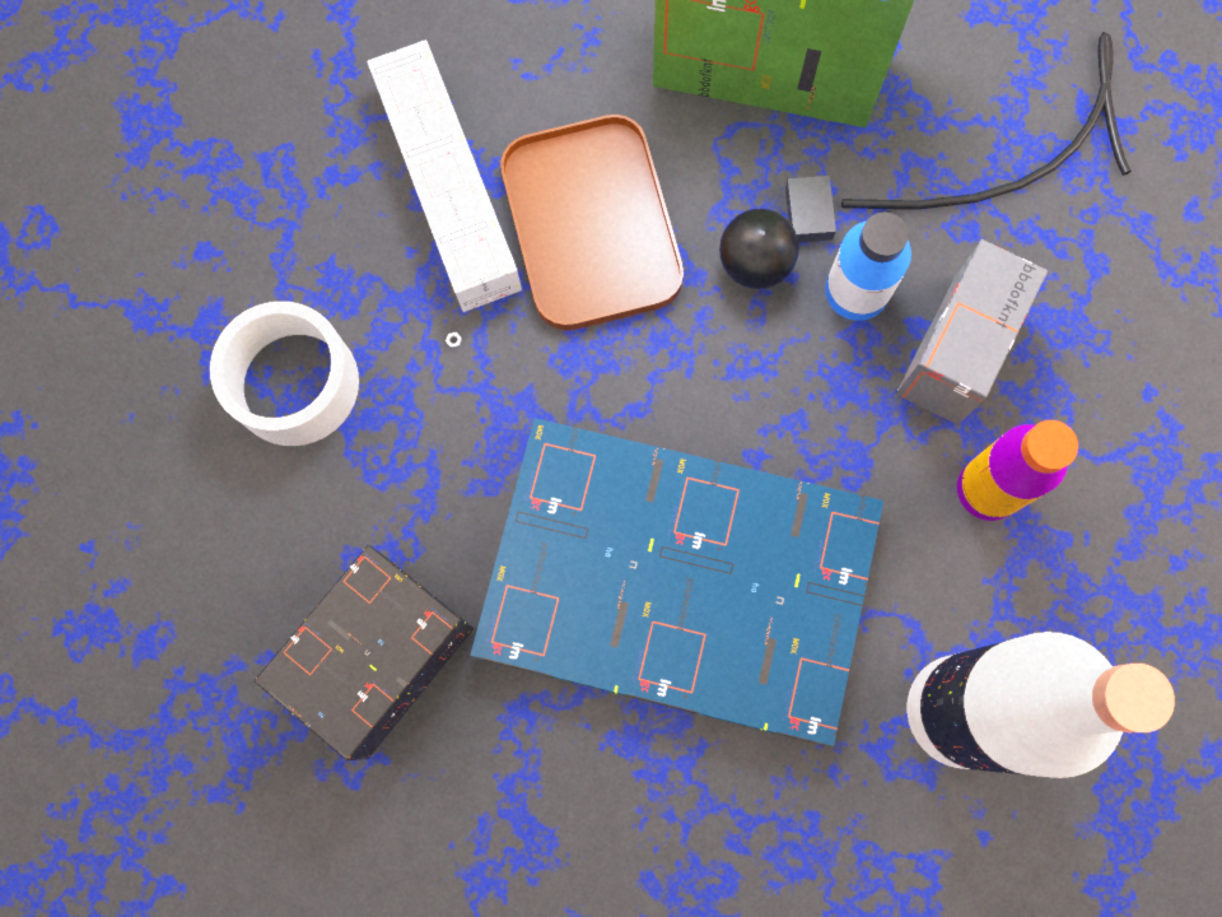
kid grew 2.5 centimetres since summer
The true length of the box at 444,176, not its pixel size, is 20 centimetres.
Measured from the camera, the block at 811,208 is 90.1 centimetres away.
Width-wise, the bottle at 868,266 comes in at 4.5 centimetres.
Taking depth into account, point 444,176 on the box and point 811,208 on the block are 26.8 centimetres apart.
